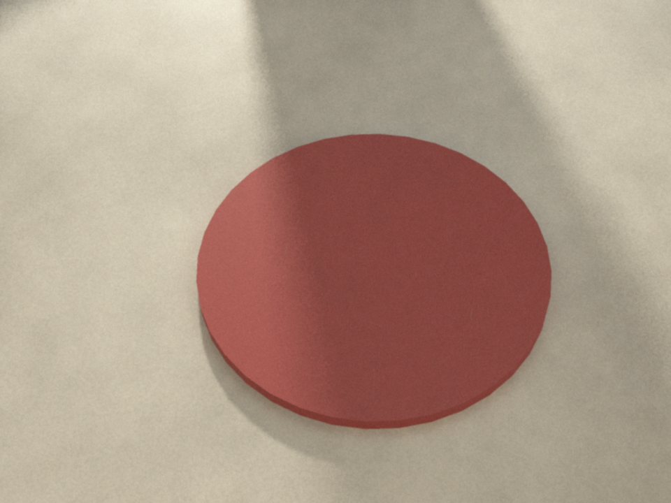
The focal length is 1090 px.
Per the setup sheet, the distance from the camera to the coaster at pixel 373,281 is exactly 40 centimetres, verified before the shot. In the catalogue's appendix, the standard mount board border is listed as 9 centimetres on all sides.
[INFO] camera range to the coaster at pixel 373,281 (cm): 40
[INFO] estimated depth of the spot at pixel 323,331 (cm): 39
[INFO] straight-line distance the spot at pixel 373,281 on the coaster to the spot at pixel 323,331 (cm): 3
